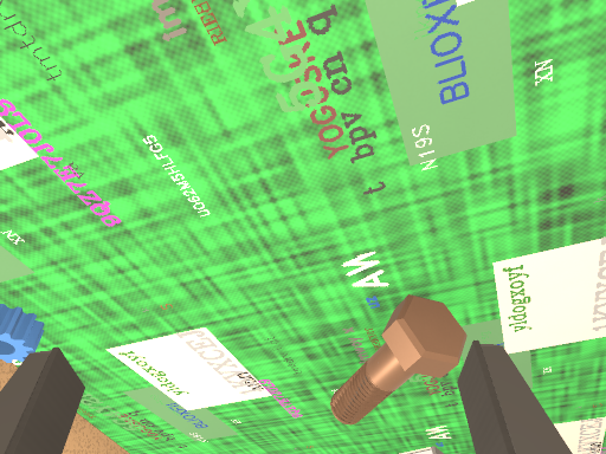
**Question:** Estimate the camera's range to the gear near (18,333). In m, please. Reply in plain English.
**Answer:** The gear near (18,333) sits about 0.173 m away.

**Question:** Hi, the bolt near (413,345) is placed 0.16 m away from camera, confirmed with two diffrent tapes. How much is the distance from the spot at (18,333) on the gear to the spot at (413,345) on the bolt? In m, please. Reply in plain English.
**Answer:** Straight line: 0.143 m.

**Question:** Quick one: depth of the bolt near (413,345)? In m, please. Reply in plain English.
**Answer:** 0.16 m from the camera.

